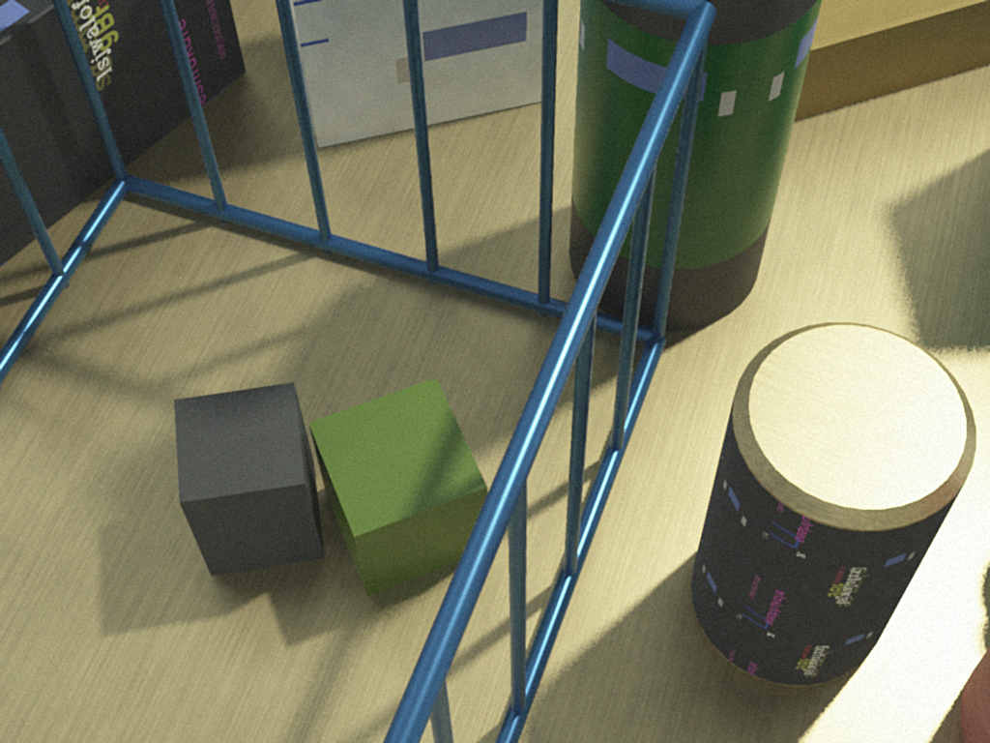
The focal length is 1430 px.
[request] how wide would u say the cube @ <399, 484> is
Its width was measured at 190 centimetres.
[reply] It looks closer to 5 centimetres, so I'd double-check that 190 centimetres.
